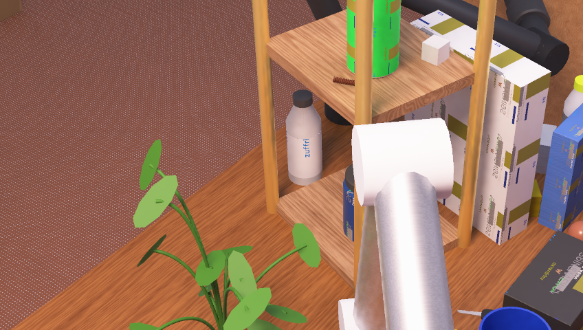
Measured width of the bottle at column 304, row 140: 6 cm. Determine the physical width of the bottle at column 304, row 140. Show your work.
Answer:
Real size ≈ 6.0 cm (as stated)
So the width is 6.0 cm.
